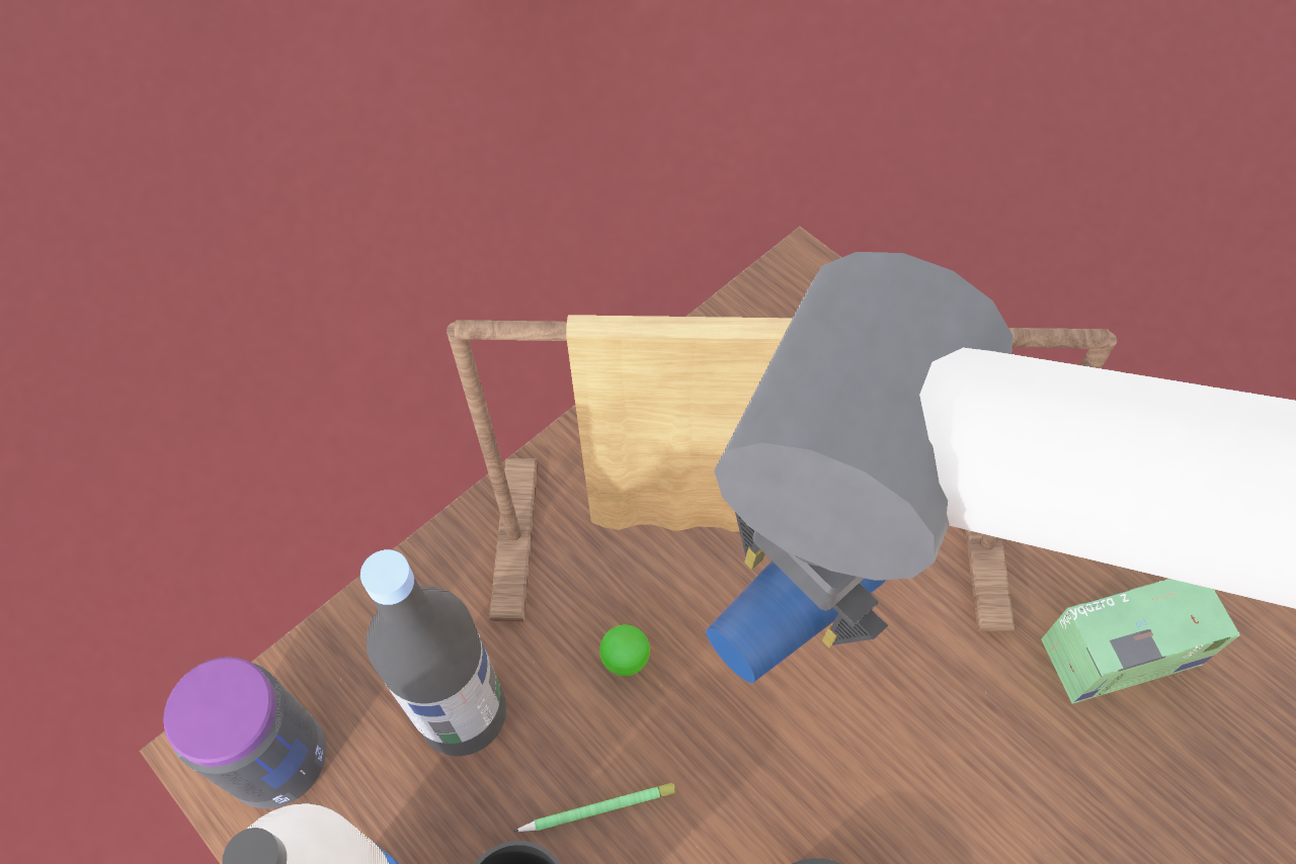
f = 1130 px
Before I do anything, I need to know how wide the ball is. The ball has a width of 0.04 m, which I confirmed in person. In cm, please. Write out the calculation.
Real size = 4.0 cm, as given
Answer: 4.0 cm
